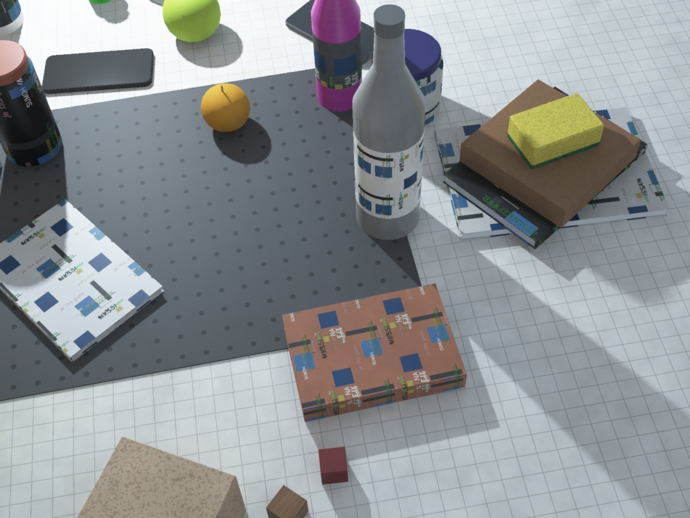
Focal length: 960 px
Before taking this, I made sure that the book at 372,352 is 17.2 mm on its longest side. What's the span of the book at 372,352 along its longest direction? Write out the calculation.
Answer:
17.2 mm can't be right, so I'll go by the picture.
Depth ≈ 101.3 cm
Edge pixels: (292, 368), (452, 333)
Span in the image = √((452 − 292)² + (368 − 333)²) = 164 px
Actual span = depth × span in the image ÷ focal length = 101.3 × 164 ÷ 960 = 17.3 cm
